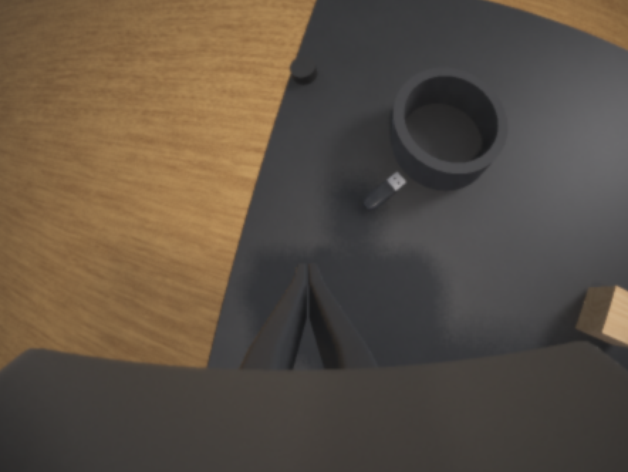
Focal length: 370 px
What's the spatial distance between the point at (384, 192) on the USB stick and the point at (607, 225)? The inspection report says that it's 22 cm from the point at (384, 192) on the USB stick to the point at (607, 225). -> It comes to 22 cm.
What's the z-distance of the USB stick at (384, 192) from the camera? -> The camera is 29.8 cm from the USB stick at (384, 192).
